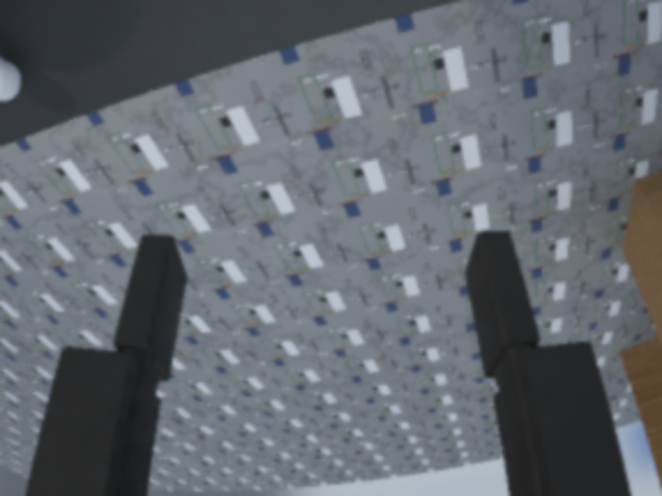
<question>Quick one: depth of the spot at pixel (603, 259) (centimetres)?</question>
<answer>195.6 cm</answer>
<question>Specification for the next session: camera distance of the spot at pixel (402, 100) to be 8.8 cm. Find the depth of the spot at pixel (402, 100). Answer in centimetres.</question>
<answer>136.2 cm</answer>
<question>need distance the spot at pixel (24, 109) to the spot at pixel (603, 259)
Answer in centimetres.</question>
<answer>207.7 cm</answer>
